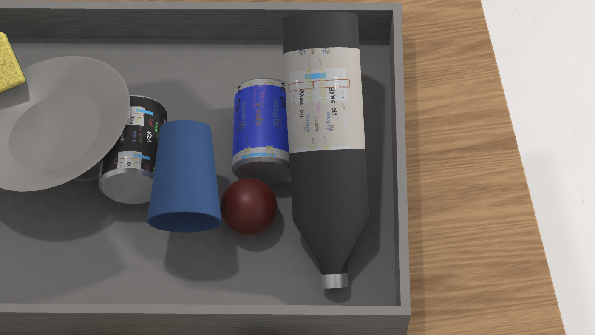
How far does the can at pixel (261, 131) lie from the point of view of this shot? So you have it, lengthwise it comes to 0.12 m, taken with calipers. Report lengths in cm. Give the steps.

True size = 12.0 cm, as given
Edges: (261, 78), (261, 180)
Size in the image = 180 - 78 = 102 px
Focal length: about 1390 px
Depth = focal length * true size / size in the image = 1390 * 12.0 / 102 = 163.5 cm
